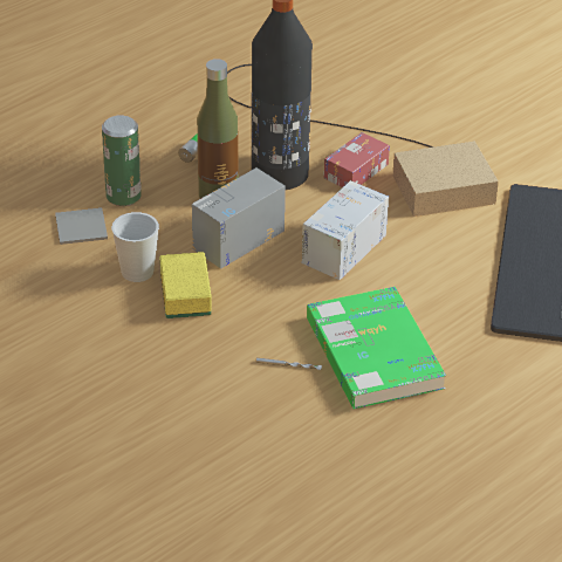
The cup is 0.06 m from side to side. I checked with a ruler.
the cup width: 0.06 m
